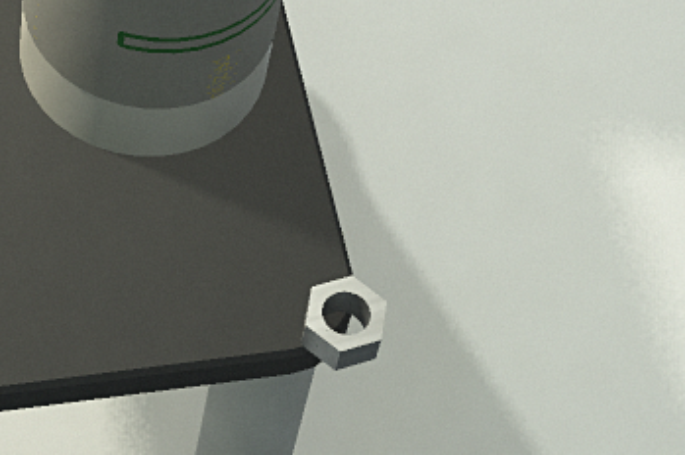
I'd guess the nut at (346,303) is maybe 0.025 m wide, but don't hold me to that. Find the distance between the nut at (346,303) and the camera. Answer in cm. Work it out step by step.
True span ≈ 1.2 cm
Edges: (307, 317), (380, 329)
Span in pixels = √((380 - 307)² + (329 - 317)²) = 74 px
Focal length ≈ 2730 px
Distance = focal length · true span / span in pixels = 2730 · 1.2 / 74 = 44.3 cm
